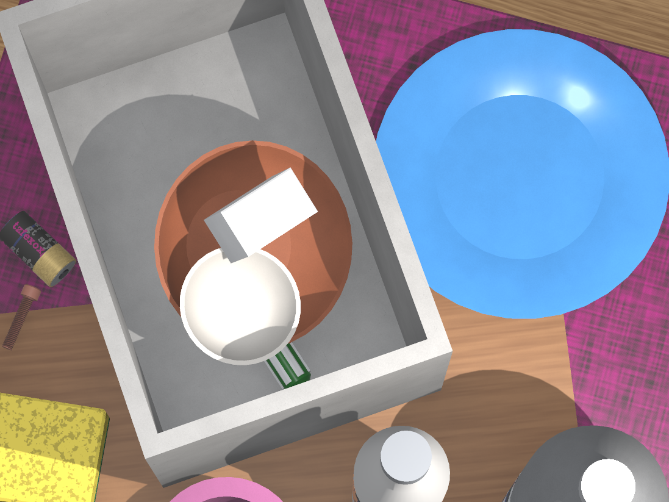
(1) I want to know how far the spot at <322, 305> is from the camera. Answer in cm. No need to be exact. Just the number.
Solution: 169
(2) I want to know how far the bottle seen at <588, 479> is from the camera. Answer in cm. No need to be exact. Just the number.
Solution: 139
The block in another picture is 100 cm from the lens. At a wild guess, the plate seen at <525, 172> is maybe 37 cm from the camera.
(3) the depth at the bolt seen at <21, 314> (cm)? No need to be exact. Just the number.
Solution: 171
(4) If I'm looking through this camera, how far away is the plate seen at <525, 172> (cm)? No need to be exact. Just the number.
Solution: 174
